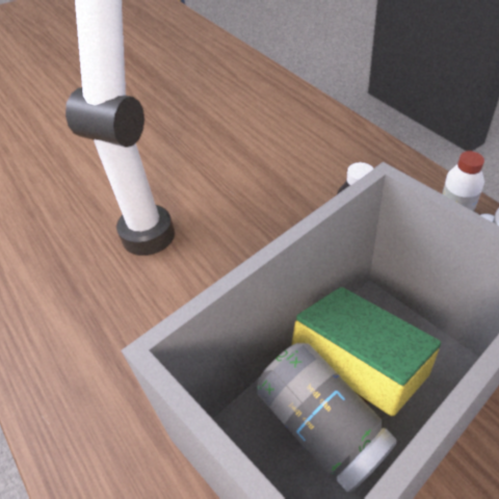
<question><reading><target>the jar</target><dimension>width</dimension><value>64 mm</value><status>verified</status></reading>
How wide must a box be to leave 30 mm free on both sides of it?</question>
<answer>124 mm.</answer>
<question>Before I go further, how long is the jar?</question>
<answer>Approx. 125 mm.</answer>
